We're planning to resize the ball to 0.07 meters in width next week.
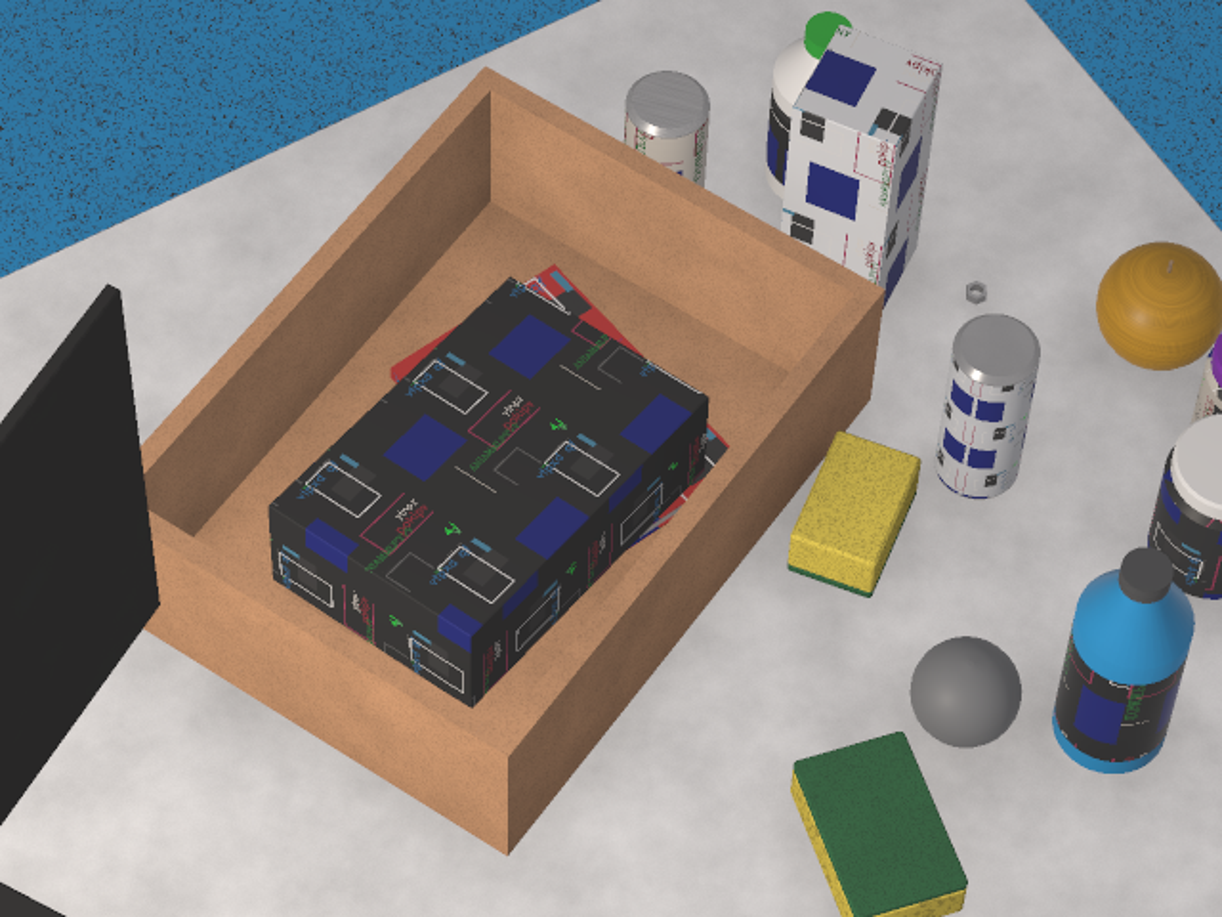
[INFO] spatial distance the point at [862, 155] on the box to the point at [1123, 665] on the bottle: 0.36 meters.
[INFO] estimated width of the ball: 0.06 meters.
